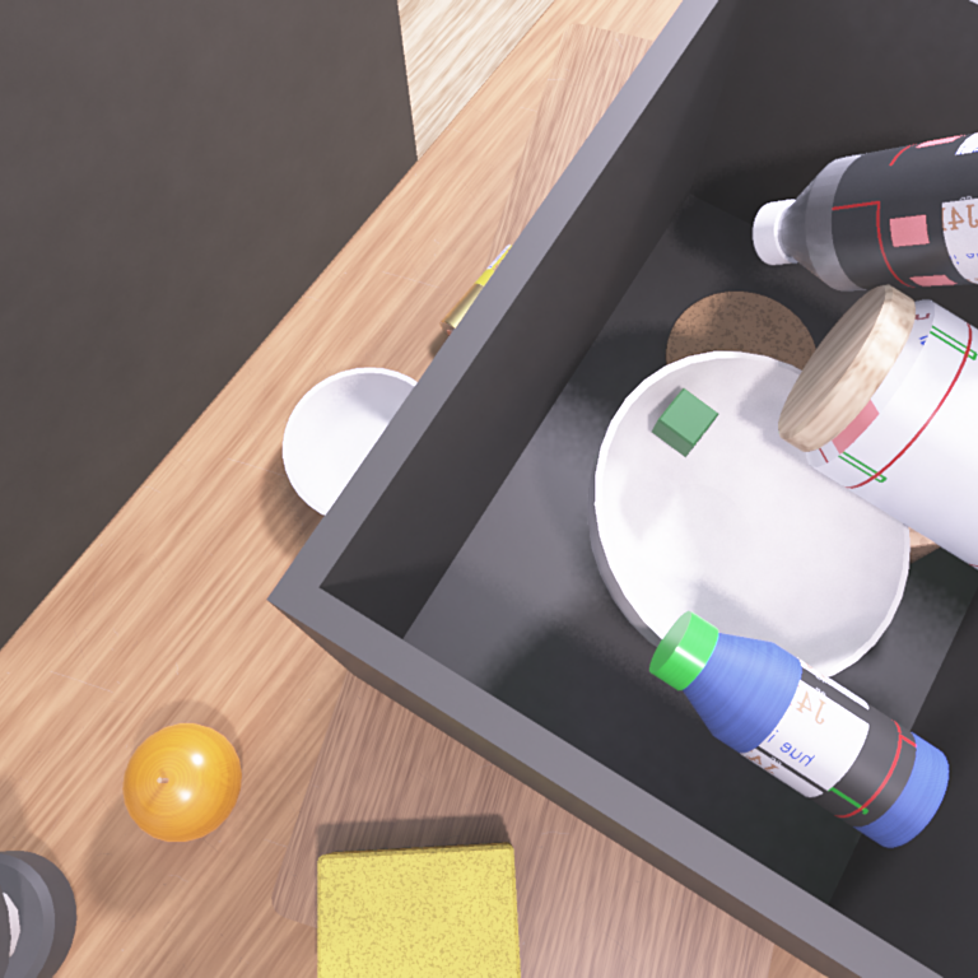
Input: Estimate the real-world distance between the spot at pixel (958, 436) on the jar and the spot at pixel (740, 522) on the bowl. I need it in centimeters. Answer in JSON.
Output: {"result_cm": 14.1}
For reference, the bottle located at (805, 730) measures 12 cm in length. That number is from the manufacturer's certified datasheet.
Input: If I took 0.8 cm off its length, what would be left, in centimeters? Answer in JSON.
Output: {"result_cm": 11.2}
